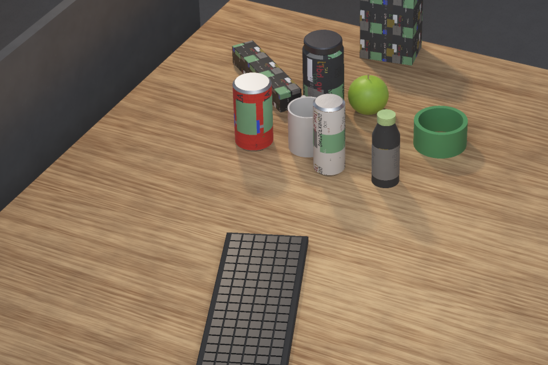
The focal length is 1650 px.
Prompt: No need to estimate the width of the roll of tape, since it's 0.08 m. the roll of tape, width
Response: 0.08 m

